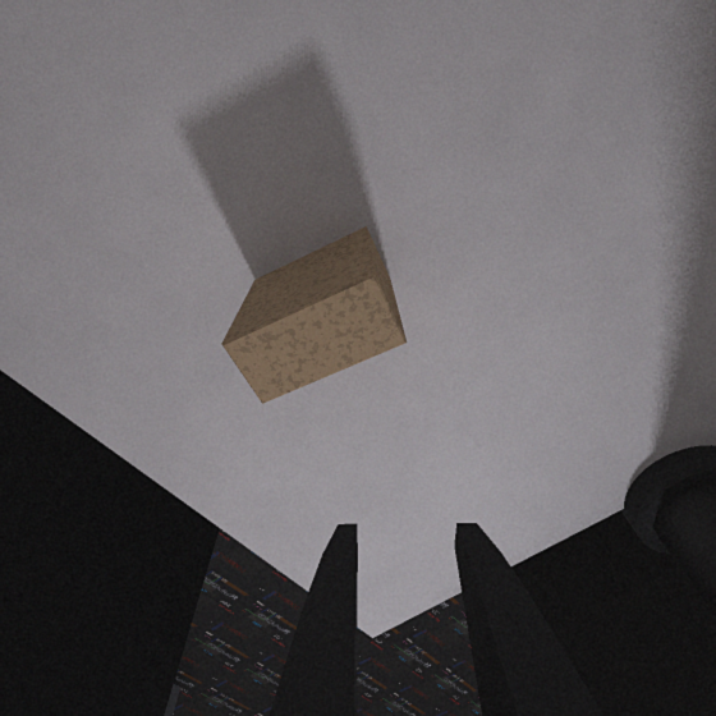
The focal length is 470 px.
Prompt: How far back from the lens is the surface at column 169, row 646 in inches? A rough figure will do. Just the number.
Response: 24

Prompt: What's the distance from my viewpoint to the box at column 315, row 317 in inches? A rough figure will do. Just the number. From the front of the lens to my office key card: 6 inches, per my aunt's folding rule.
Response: 7

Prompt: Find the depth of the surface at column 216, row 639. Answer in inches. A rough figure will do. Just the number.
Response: 68

